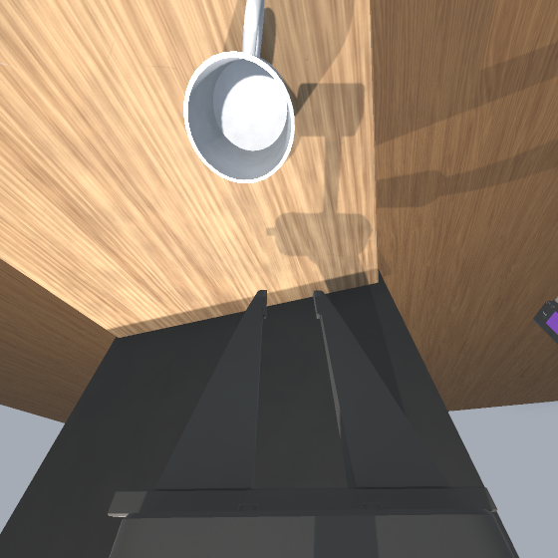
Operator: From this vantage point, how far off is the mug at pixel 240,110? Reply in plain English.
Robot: About 25.4 cm from the camera.
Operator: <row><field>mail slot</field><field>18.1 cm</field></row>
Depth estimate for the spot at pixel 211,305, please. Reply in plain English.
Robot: Somewhere near 49.3 cm.
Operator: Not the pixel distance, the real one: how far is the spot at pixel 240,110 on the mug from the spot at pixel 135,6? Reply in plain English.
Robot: Close to 11.5 cm.
